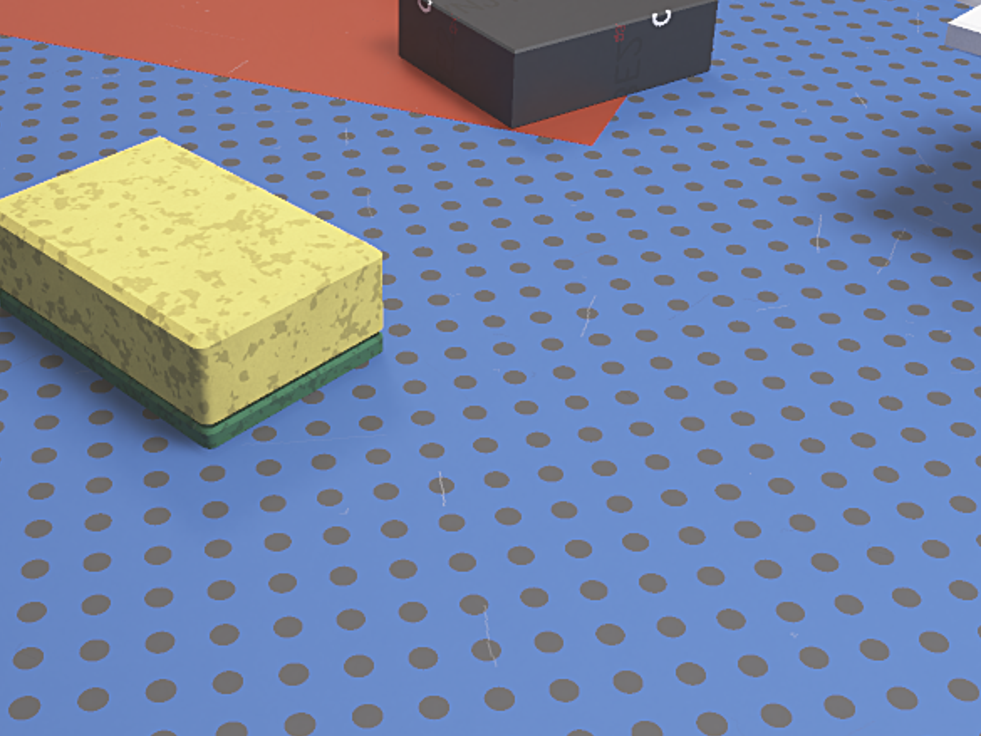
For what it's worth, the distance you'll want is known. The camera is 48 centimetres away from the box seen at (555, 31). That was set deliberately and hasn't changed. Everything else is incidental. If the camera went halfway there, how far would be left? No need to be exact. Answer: 24 centimetres
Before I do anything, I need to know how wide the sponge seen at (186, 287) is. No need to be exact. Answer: 6 centimetres
